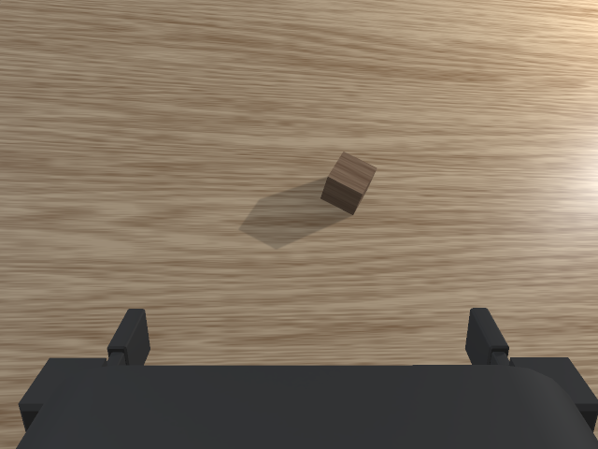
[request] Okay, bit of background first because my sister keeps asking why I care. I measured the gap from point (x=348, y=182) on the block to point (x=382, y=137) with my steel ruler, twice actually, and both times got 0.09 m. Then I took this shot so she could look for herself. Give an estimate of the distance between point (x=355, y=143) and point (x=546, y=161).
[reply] Approximately 0.175 m.
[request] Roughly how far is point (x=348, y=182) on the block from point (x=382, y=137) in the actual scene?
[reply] 0.09 m.
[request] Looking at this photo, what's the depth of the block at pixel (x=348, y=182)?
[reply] Approximately 0.411 m.
